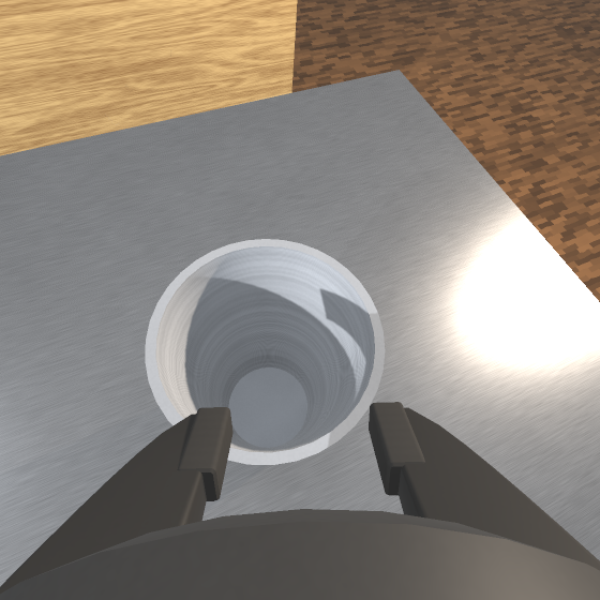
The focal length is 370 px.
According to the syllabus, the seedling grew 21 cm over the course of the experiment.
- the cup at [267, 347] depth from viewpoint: 19.2 cm
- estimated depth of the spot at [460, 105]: 138.5 cm
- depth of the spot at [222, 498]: 18.7 cm
